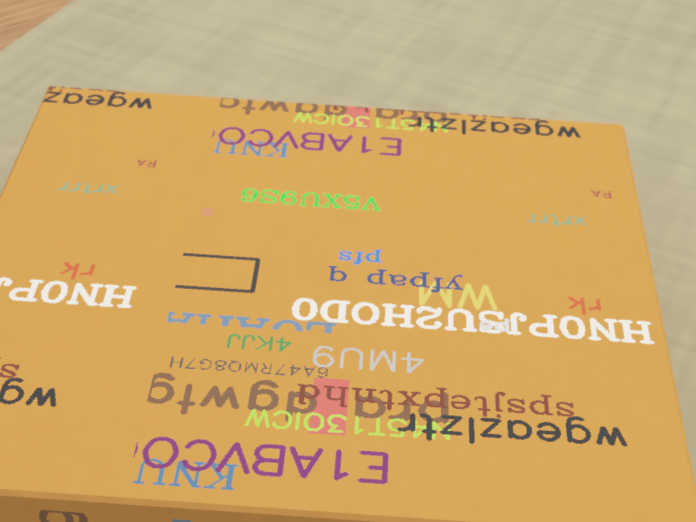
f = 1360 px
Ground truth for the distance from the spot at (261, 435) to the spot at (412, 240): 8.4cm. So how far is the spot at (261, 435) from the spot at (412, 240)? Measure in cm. 8.4cm
